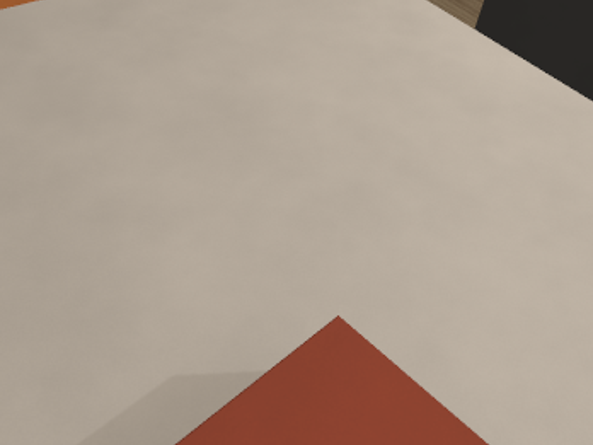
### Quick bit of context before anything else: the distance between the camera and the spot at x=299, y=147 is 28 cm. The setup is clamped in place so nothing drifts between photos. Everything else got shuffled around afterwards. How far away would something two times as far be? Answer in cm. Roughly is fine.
56 cm.

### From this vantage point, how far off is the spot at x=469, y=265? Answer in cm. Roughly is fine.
24 cm.

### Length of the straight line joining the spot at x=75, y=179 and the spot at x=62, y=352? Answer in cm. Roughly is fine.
8 cm.

